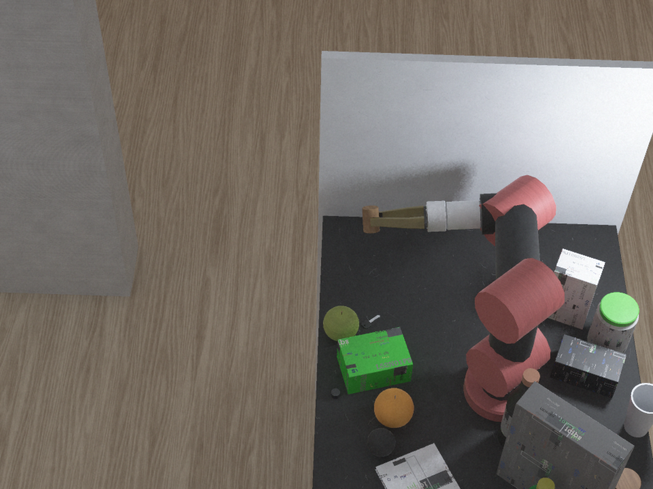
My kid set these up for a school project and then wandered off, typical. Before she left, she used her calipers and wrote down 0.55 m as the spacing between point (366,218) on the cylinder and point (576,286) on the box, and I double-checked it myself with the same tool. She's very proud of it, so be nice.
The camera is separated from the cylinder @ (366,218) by 3.01 m.
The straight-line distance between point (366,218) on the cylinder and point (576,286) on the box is 0.55 m.
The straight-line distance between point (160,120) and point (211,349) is 1.14 m.
